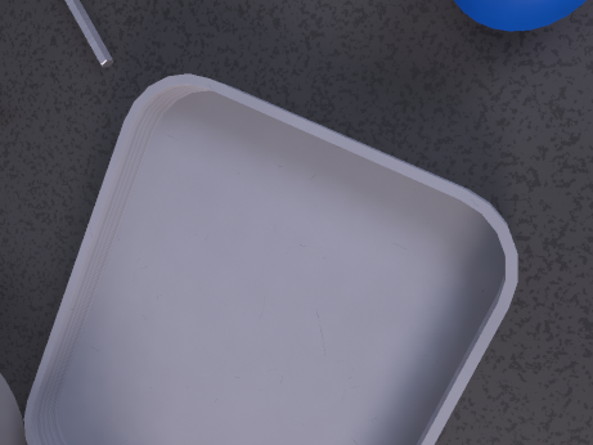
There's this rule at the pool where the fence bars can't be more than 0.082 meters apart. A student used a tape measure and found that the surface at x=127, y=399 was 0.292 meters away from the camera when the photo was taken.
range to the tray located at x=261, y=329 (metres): 0.268
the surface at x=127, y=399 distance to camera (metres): 0.292
